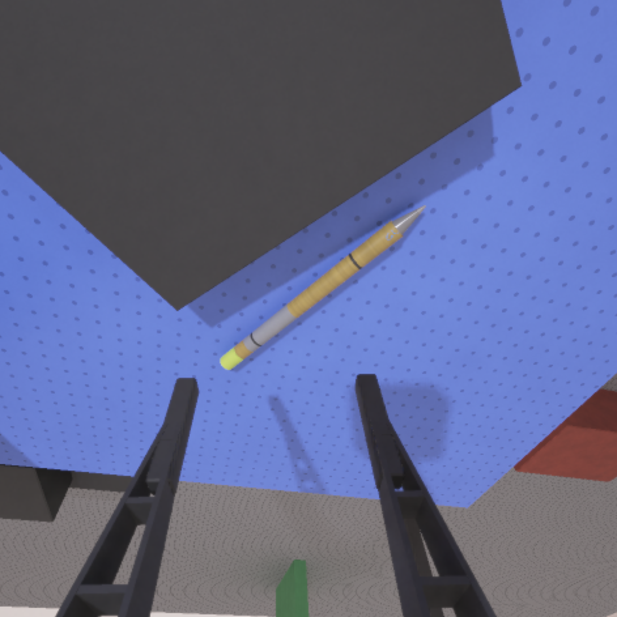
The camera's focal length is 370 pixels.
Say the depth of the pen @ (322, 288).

18.5 cm.

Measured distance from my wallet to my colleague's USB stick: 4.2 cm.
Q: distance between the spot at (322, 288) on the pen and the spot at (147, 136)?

9.8 cm.

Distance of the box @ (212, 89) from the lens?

12 cm.

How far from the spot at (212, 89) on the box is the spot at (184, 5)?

2.1 cm.

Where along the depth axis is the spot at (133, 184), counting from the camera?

13.4 cm.

